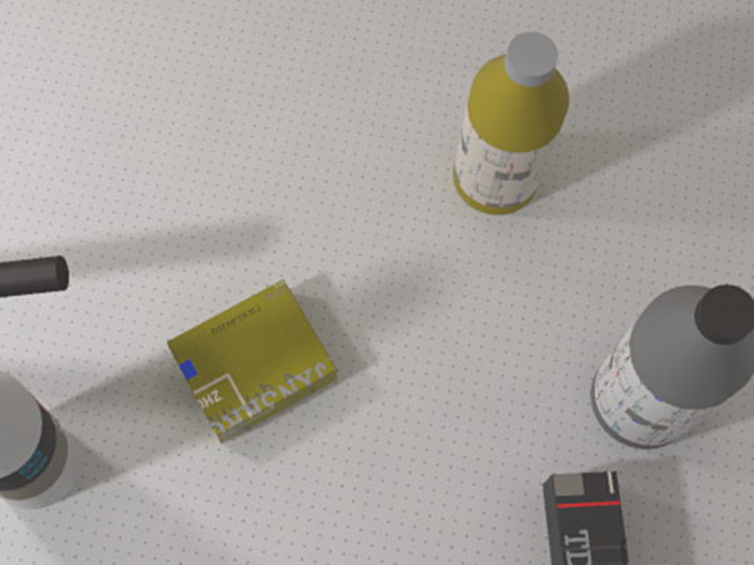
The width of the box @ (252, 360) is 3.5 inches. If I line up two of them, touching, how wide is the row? 7 inches
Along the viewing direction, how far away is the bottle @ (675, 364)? roughly 27 inches
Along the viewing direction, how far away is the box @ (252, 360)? roughly 32.3 inches
